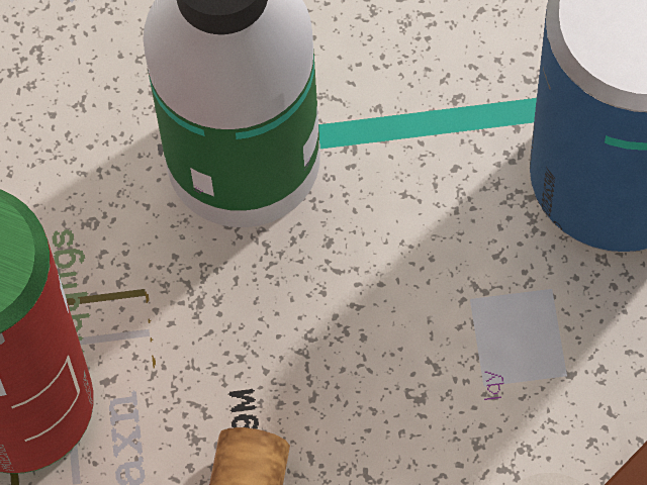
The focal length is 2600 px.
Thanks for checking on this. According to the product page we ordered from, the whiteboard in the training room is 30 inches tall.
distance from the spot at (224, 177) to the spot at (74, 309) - 3 inches
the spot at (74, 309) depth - 37 inches
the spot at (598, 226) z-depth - 36 inches
